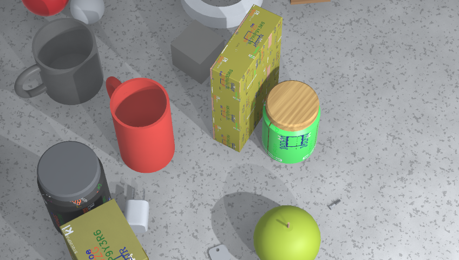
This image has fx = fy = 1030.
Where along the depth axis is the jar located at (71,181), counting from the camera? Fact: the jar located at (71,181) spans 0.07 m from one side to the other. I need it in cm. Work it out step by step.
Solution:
Actual span = 7.0 cm (as stated)
Endpoints: (42, 196), (103, 171)
Apparent span = √((103 - 42)² + (196 - 171)²) = 66 px
Distance = focal length · actual span / apparent span = 1030 · 7.0 / 66 = 109.2 cm
